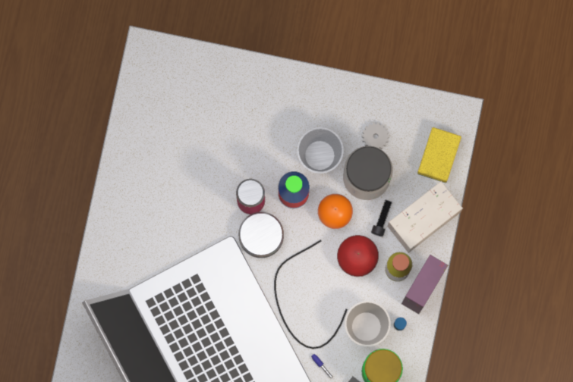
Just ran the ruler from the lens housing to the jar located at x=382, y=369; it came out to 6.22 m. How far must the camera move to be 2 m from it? Going by the figure you gave, it's 4.22 m.
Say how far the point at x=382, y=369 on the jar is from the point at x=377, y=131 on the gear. From the point at x=382, y=369 on the jar to the point at x=377, y=131 on the gear it is 0.54 m.
